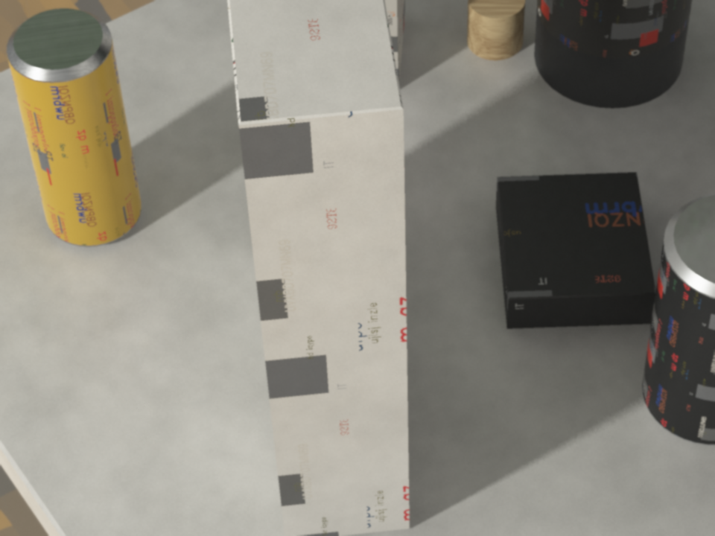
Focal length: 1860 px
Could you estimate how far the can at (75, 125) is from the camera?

roughly 94.4 centimetres

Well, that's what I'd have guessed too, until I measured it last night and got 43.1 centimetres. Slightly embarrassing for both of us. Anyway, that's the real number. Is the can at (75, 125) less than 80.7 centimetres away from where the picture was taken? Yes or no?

yes

